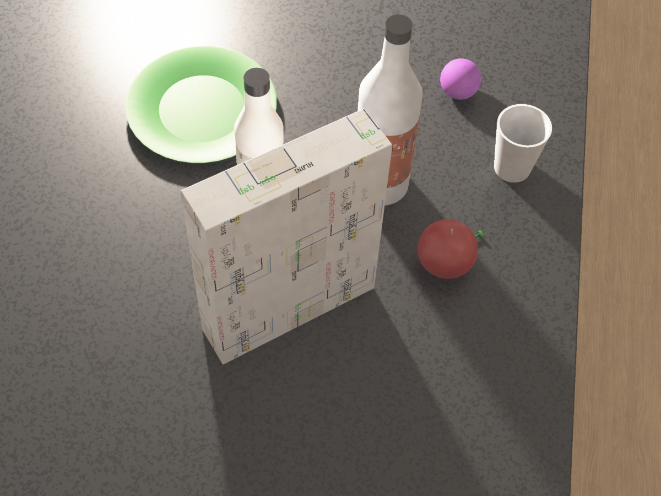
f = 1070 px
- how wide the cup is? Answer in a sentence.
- Measured across, the cup comes to 6.4 cm.
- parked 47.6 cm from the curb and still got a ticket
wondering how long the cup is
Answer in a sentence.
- The true length of the cup, not its pixel size, is 10.5 cm.
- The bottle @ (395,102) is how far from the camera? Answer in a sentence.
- The bottle @ (395,102) is at a depth of 125.4 cm.
